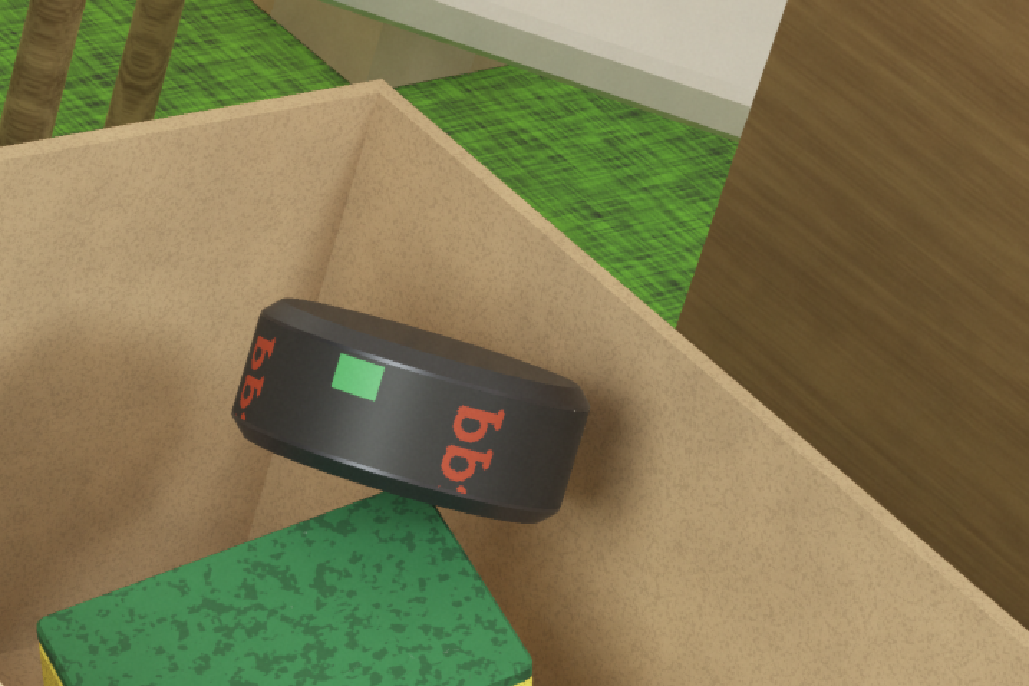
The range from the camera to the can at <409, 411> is 4 feet.
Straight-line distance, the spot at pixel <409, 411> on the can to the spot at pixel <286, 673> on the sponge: 0.2 feet.
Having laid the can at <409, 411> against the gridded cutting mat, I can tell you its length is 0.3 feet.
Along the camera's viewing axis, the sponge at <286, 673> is 4.4 feet out.
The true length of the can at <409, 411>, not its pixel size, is 0.3 feet.
